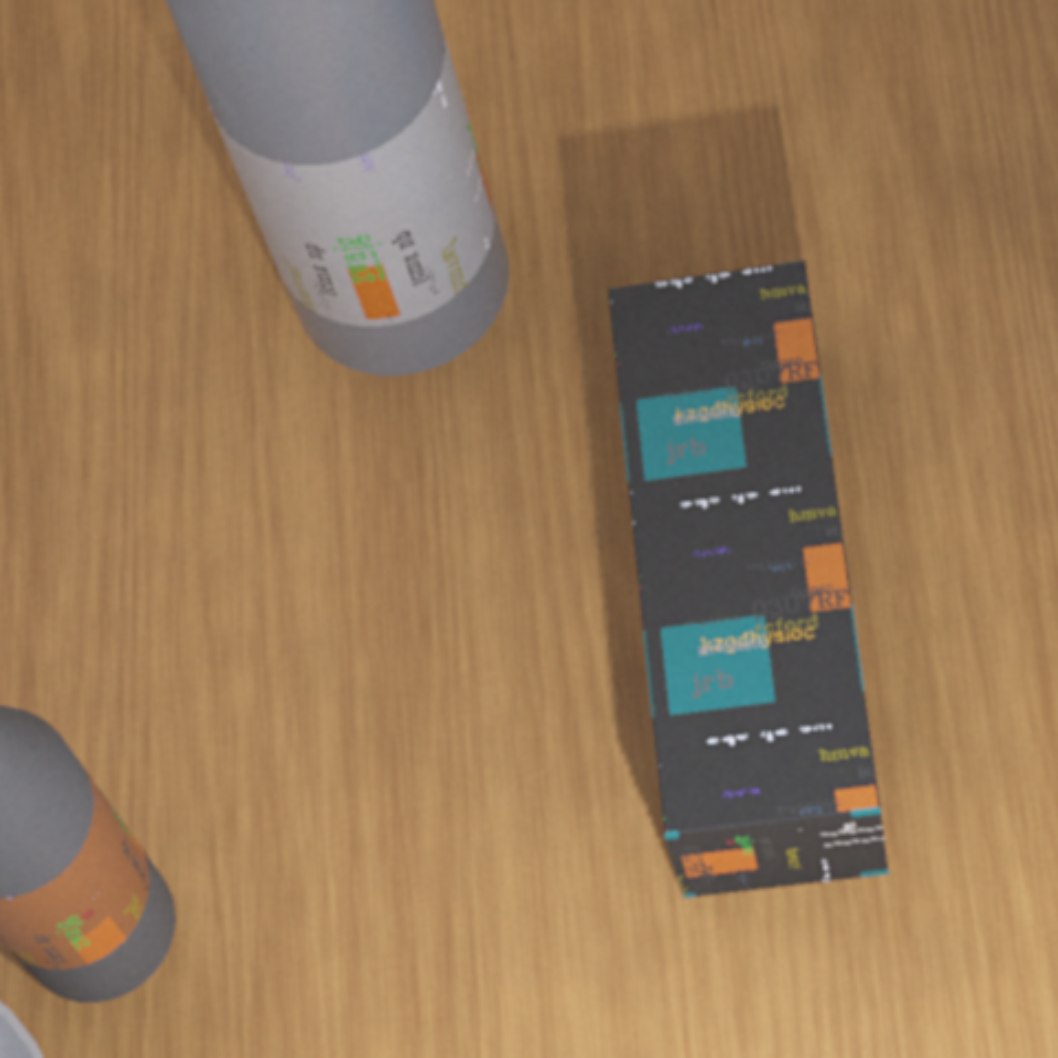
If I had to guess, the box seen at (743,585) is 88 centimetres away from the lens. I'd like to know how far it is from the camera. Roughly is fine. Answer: 112 centimetres
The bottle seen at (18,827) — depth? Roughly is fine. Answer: 103 centimetres
